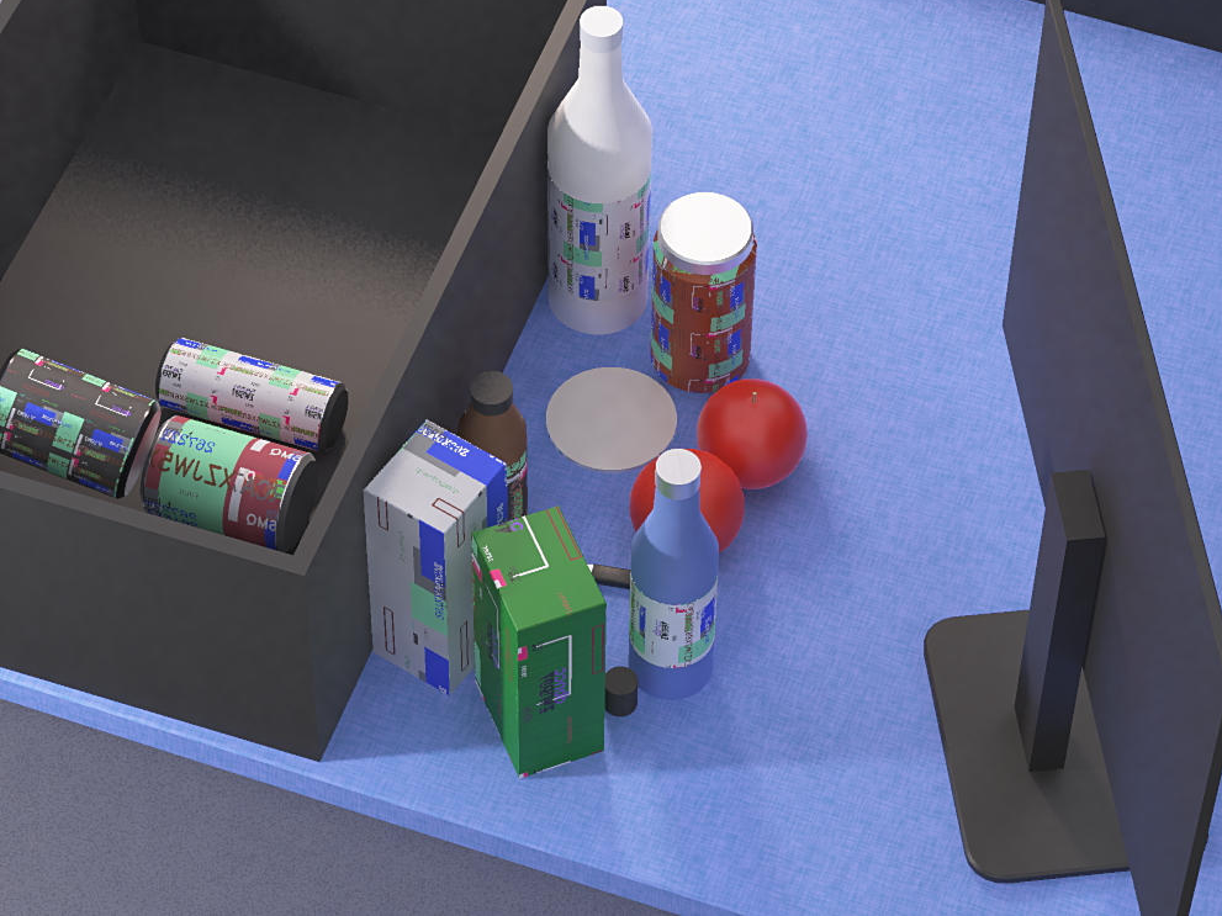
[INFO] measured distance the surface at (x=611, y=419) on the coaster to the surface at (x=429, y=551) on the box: 0.31 m.
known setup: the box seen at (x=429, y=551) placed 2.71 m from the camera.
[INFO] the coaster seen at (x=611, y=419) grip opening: 0.1 m.
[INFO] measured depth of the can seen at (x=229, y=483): 2.85 m.
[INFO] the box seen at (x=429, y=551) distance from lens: 2.71 m.
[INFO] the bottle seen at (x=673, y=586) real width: 0.06 m.
